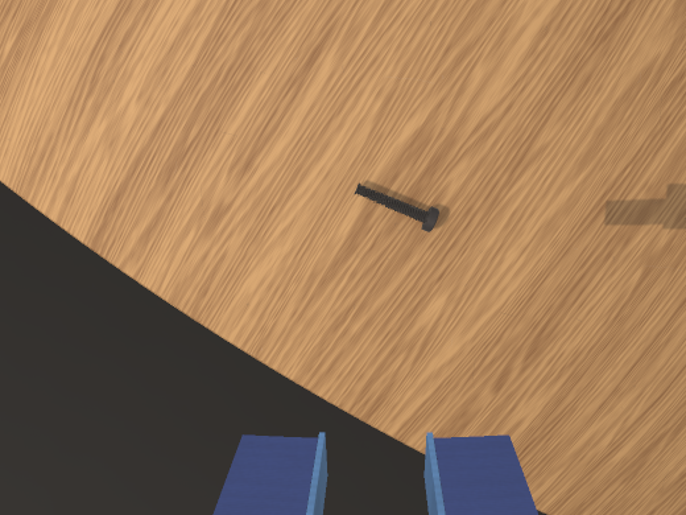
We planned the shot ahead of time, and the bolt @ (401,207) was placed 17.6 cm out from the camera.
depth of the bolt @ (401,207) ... 17.6 cm
